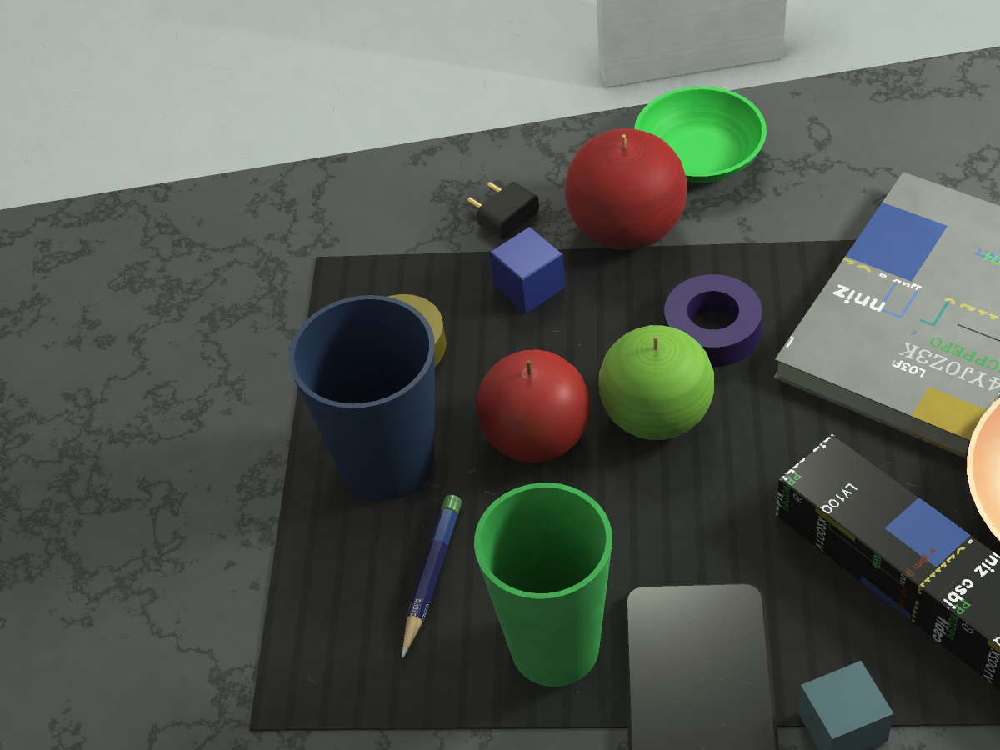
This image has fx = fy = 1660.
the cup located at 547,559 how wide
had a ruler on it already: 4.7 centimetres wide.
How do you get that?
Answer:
Real size = 4.7 cm (as stated)
So the width is 4.7 cm.
